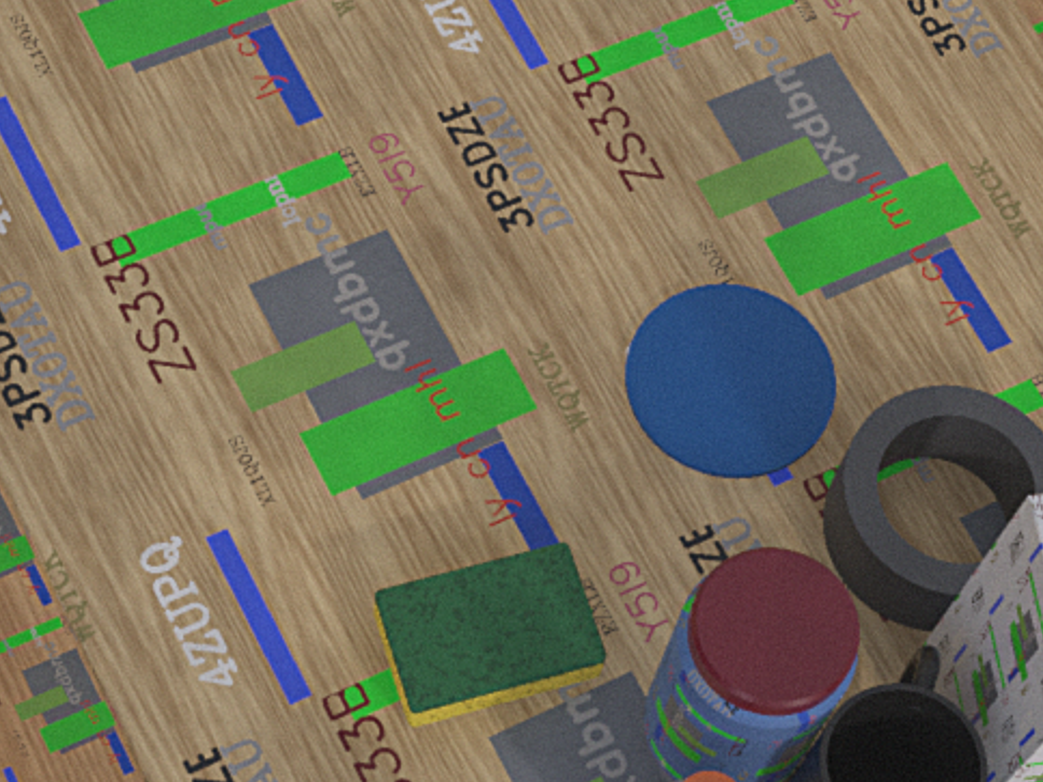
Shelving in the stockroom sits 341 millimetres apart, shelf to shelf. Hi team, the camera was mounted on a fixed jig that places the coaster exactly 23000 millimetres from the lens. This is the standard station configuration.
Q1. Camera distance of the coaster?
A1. That 23000 millimetres doesn't fit this picture. I'd estimate 1152 millimetres.

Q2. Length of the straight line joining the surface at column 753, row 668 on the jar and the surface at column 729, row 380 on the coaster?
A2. approximately 235 millimetres

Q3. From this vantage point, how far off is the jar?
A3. approximately 964 millimetres

